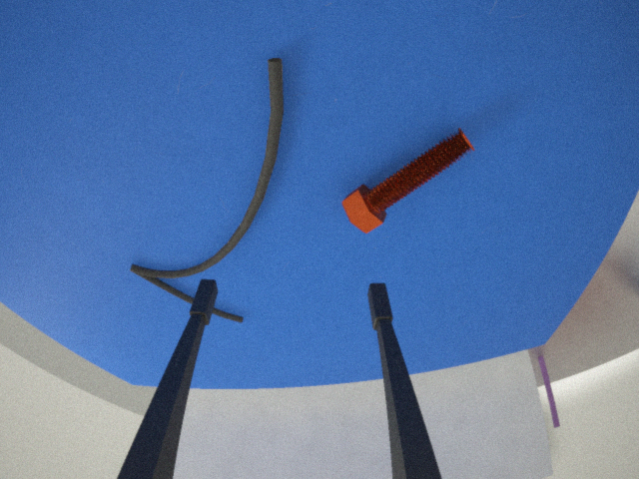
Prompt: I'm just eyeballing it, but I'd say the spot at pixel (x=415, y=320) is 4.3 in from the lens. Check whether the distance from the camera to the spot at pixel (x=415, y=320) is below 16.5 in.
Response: yes

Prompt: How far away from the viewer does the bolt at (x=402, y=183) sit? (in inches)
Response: Roughly 7.1 in.

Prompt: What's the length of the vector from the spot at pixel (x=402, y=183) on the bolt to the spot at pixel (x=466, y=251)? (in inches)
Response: Roughly 4.6 in.

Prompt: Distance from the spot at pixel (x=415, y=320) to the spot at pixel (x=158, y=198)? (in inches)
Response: 11.3 in or so.

